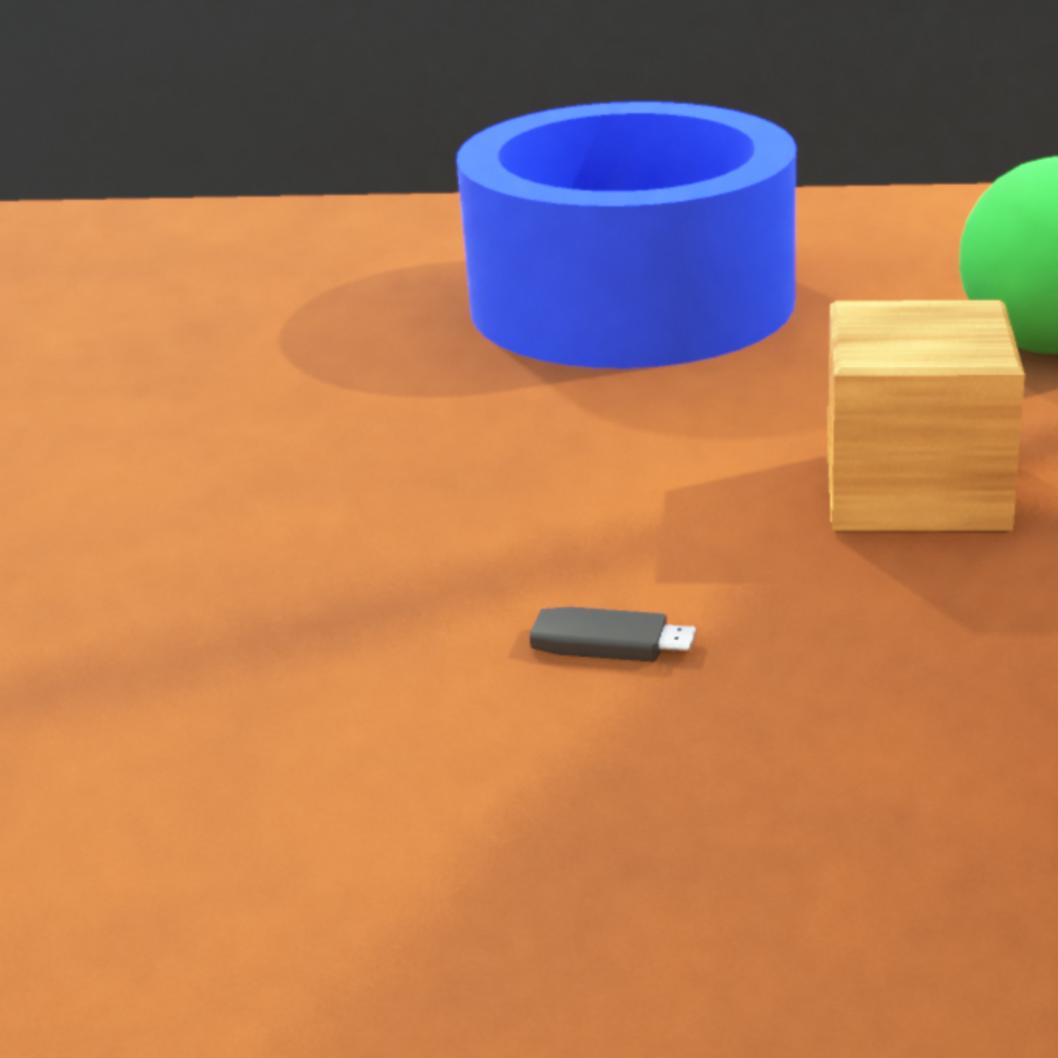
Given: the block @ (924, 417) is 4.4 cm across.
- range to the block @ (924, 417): 42.1 cm.
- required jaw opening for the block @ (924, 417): 4.4 cm.
